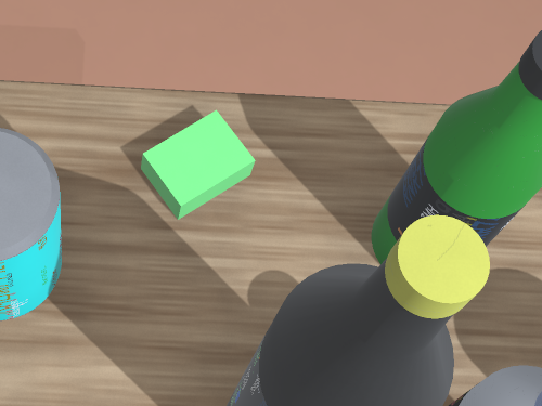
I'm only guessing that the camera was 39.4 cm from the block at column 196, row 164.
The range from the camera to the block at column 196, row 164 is 68.2 cm.
